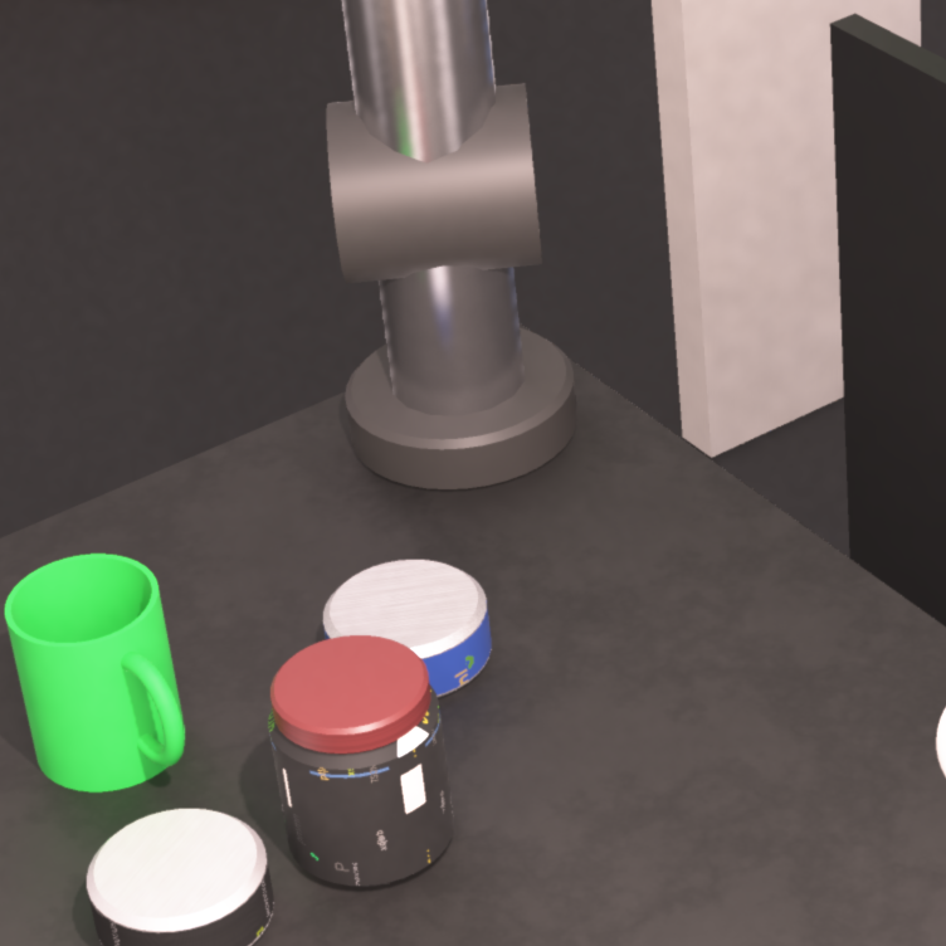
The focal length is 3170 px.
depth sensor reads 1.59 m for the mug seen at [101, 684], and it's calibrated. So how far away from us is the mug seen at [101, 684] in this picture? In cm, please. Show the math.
Distance = 159.0 cm (from the question)
Answer: 159.0 cm
